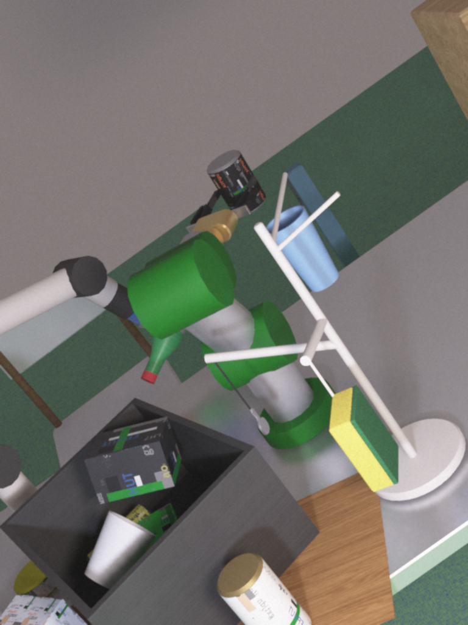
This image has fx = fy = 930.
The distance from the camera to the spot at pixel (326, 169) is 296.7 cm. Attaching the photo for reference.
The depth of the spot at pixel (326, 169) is 296.7 cm.
